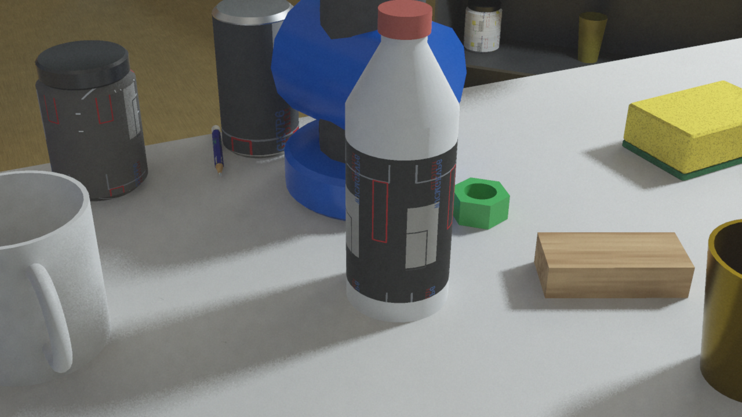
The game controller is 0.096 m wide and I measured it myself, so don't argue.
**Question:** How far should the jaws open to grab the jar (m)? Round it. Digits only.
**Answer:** 0.07

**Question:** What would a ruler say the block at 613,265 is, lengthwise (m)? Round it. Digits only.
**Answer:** 0.1

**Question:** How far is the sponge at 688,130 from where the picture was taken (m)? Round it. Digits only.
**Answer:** 0.72

